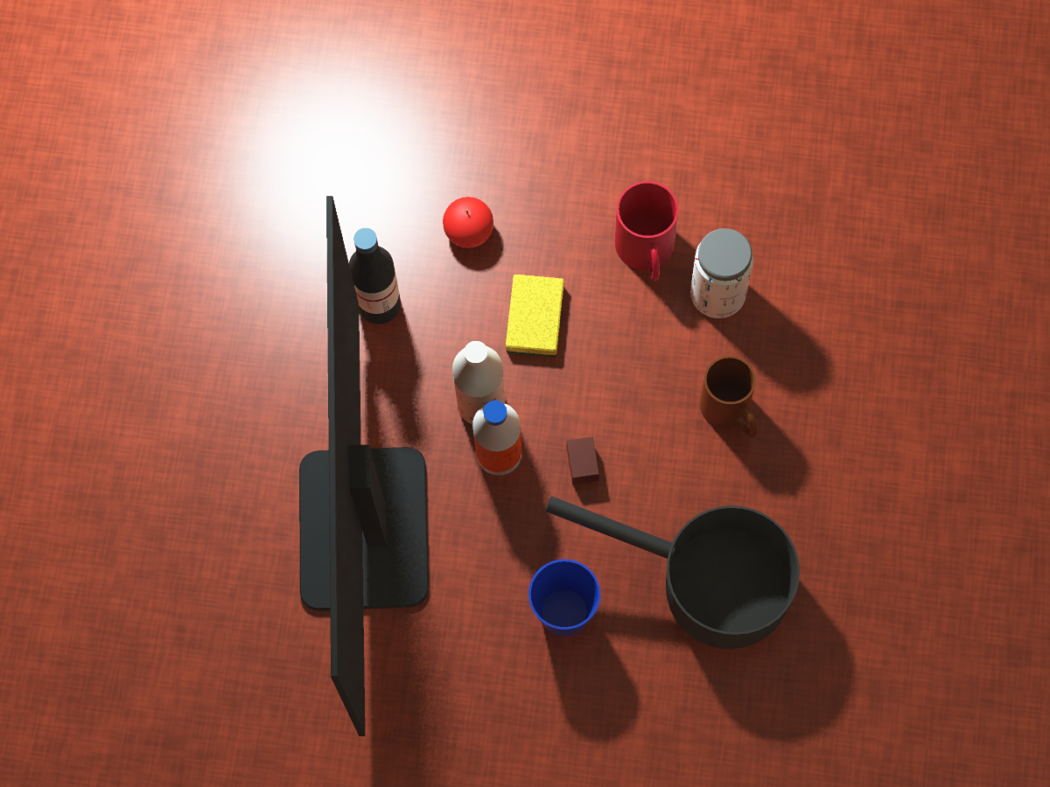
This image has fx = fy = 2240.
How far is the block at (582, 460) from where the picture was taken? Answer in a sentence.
Seen from the camera, the block at (582, 460) lies at a depth of 2.98 m.
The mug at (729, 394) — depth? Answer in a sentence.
The mug at (729, 394) has a depth from the camera of 3.04 m.
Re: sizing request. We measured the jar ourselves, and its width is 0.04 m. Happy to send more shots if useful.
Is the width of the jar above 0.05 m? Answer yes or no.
No.
